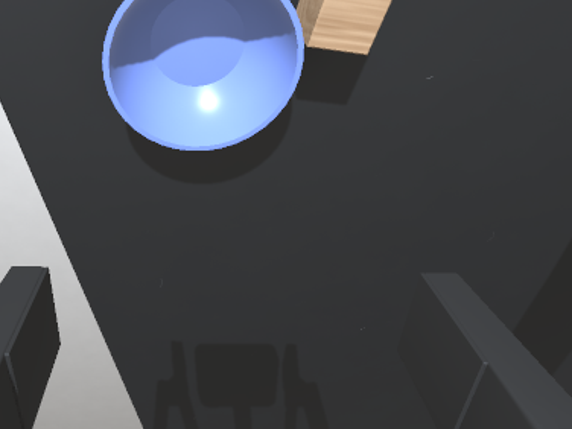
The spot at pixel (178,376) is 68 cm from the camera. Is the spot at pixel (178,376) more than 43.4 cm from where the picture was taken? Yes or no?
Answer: Yes
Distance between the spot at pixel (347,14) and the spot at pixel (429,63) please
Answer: 12 cm
